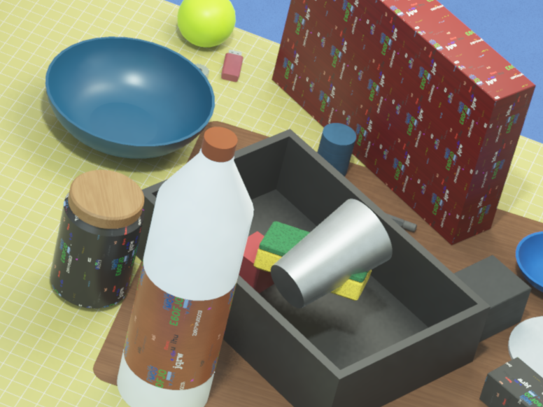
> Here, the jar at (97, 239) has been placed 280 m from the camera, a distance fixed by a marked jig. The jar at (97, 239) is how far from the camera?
Roughly 285 cm. The 280 m figure must have the wrong number or unit.
